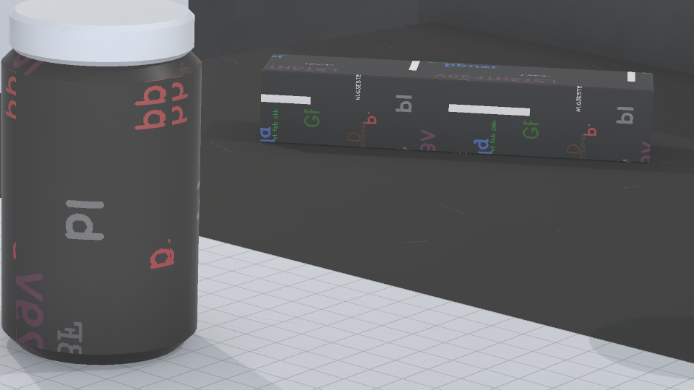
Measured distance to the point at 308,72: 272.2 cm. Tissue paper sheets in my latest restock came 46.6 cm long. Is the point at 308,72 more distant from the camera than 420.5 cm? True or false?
False
